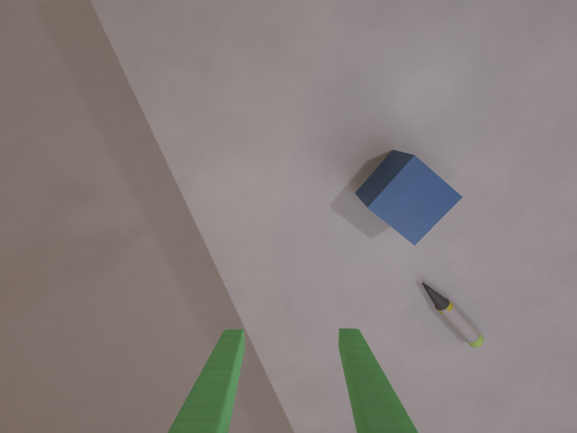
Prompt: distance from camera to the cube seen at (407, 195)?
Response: ~22.6 centimetres

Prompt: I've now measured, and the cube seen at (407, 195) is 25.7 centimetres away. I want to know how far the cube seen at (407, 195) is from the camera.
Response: 25.7 centimetres

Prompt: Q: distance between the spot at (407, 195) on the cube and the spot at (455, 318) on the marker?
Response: ~18.2 centimetres

